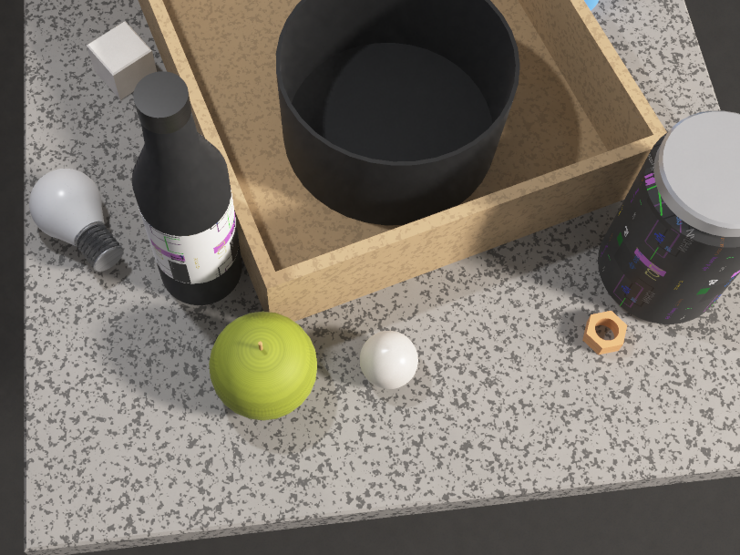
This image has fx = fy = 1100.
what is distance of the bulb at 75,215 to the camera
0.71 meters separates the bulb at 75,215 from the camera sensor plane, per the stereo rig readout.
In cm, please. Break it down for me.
Depth ~ 71.0 cm (as stated)
So the depth is 71.0 cm.
